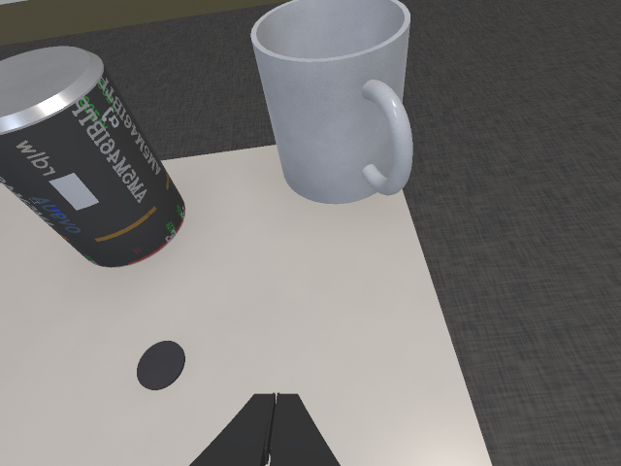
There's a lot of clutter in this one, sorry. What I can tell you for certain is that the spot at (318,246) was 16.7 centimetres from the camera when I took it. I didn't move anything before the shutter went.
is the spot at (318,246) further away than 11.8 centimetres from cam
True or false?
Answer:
true
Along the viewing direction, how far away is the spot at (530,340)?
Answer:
13.1 centimetres
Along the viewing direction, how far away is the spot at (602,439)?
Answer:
11 centimetres
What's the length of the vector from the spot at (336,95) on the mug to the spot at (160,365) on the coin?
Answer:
12.5 centimetres
